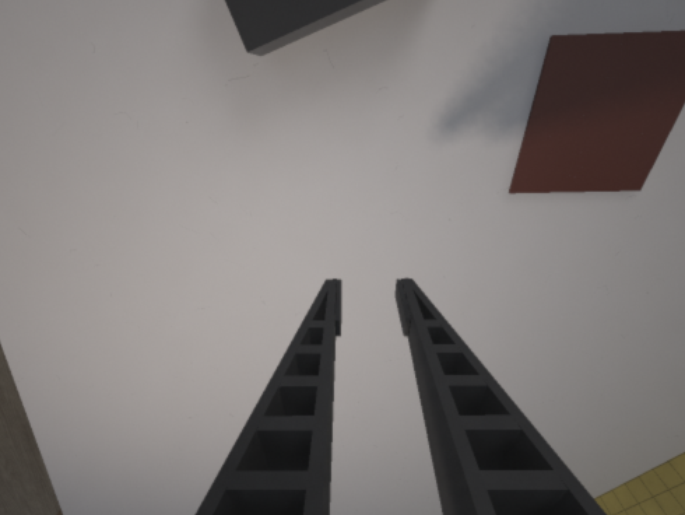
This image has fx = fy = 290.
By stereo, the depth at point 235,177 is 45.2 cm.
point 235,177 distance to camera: 45.2 cm.
